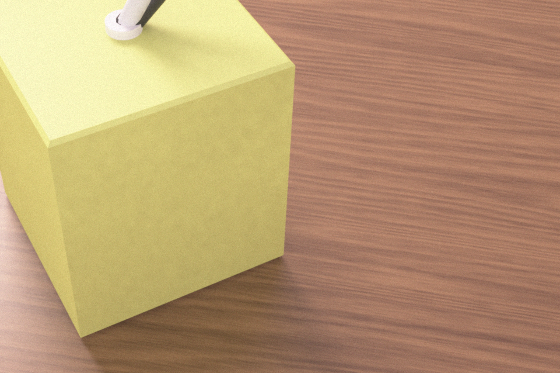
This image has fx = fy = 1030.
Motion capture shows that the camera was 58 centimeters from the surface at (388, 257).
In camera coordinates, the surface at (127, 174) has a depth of 46.9 centimeters.
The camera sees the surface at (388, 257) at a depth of 58 centimeters.
